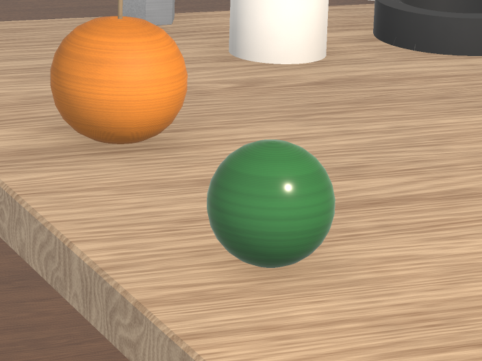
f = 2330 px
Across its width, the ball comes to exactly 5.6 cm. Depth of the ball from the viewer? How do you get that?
Actual span ≈ 5.6 cm (as stated)
Endpoints: (208, 216), (333, 191)
Span in the image = √((333 - 208)² + (216 - 191)²) = 127 px
Depth = focal length · actual span / span in the image = 2330 · 5.6 / 127 = 102.7 cm
